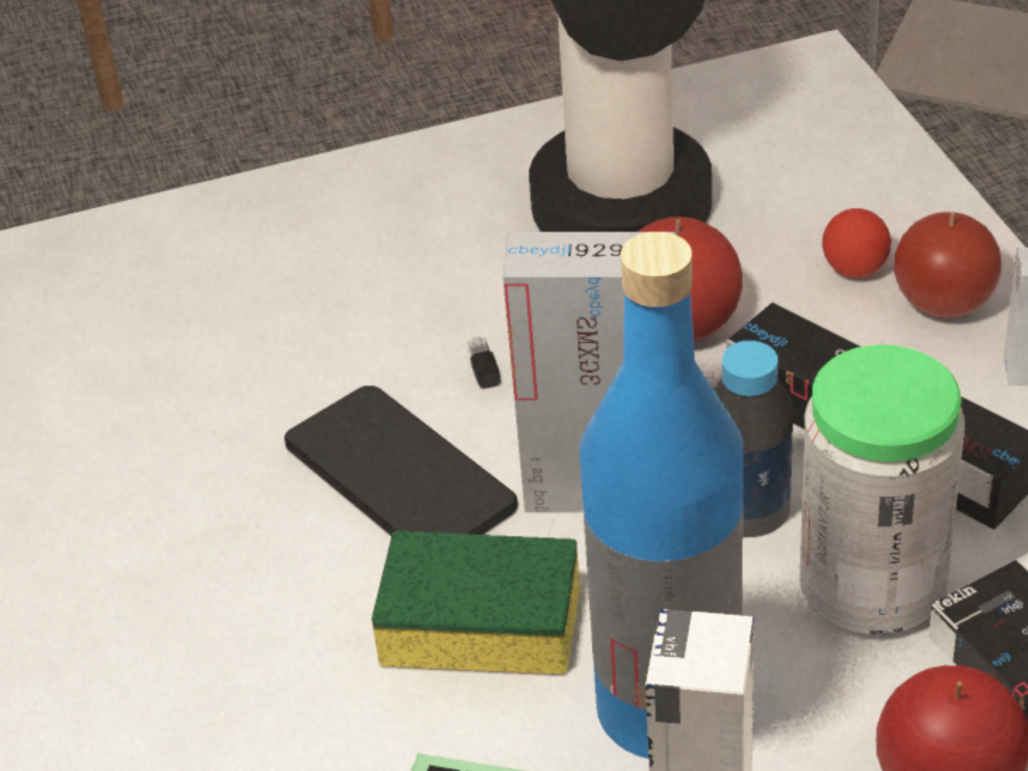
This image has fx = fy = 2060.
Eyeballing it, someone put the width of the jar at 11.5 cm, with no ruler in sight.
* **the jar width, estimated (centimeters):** 7.9
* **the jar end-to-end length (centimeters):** 15.8
